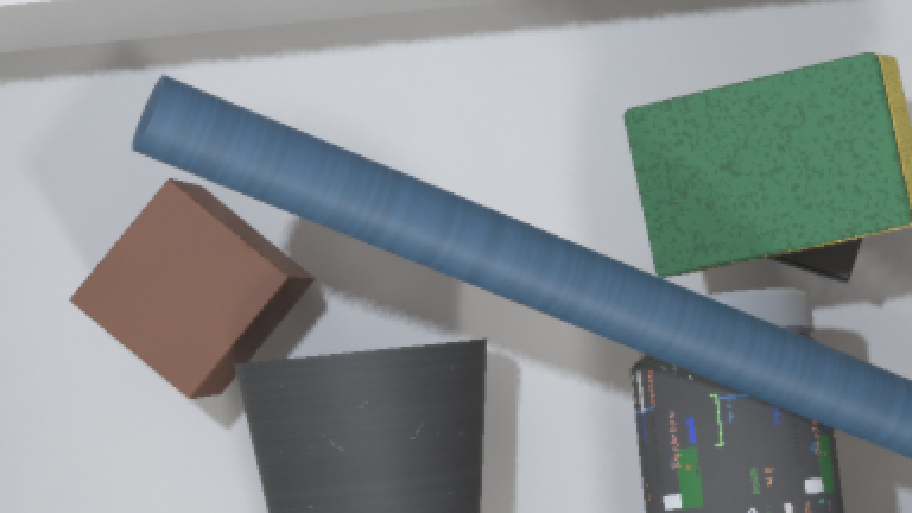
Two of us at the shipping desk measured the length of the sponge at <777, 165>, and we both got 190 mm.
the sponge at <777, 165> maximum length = 190 mm
